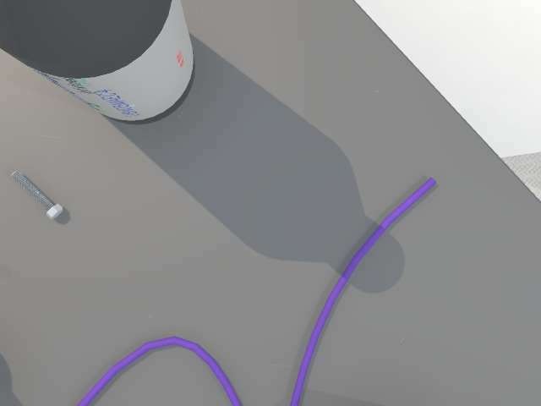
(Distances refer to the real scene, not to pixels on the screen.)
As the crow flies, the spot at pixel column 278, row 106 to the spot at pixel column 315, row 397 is 0.177 meters.
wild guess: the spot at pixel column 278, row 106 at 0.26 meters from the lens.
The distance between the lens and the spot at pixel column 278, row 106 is 0.27 meters.
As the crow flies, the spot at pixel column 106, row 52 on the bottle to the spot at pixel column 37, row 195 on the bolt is 0.141 meters.
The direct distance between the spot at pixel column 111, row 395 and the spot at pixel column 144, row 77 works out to 0.186 meters.
